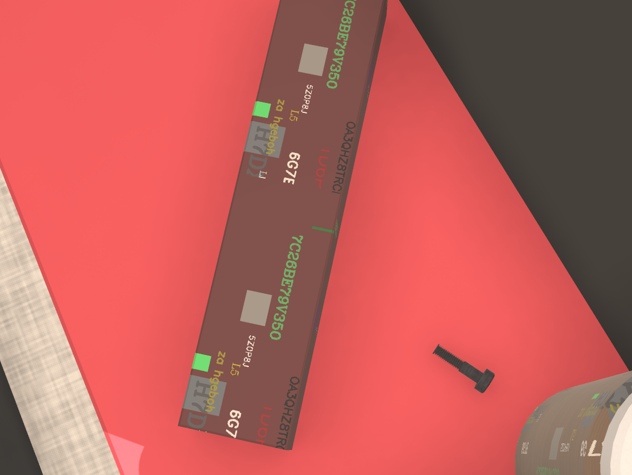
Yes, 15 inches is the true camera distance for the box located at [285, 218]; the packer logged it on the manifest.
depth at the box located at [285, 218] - 15 inches
